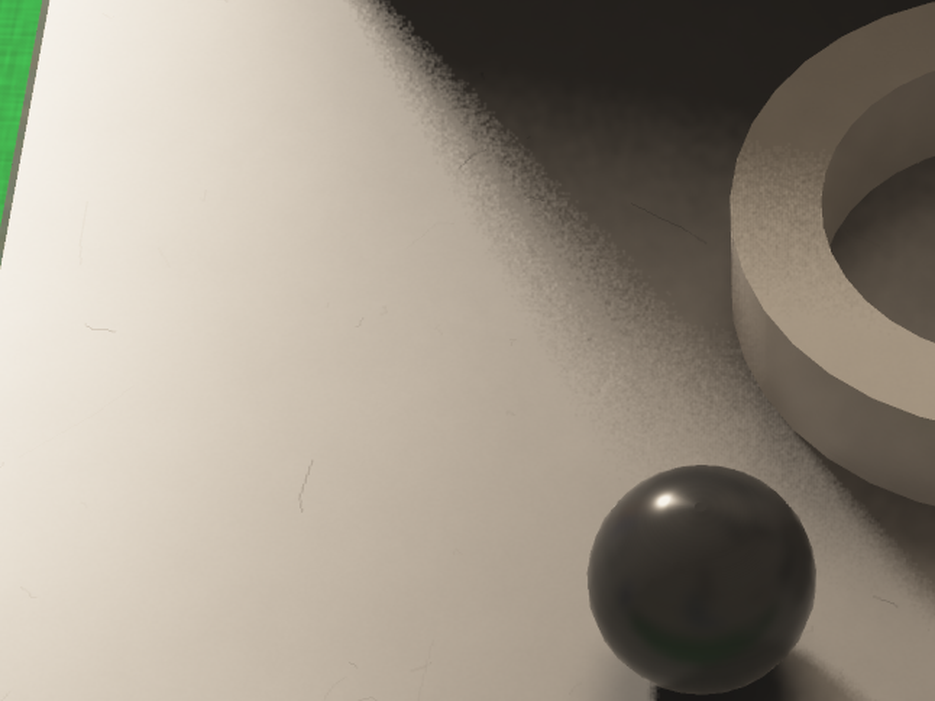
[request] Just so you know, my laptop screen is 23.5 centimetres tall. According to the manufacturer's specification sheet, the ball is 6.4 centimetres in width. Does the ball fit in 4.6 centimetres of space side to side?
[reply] no
